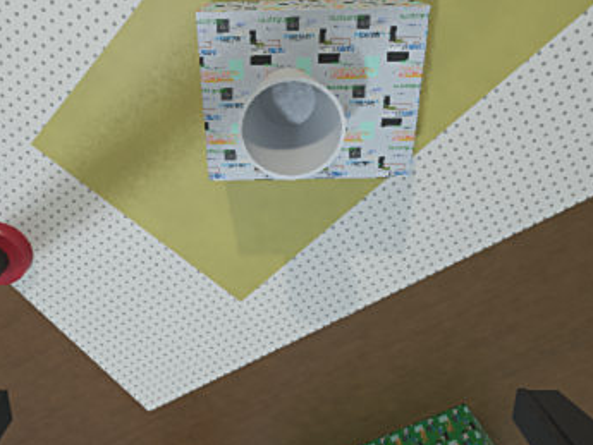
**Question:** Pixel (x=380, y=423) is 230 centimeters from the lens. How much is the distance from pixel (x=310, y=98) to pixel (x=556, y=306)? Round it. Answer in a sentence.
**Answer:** In the real scene, pixel (x=310, y=98) and pixel (x=556, y=306) are separated by 187 centimeters, point to point.

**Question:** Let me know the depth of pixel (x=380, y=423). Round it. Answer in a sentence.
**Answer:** Along the camera's viewing axis, pixel (x=380, y=423) is 230 centimeters out.

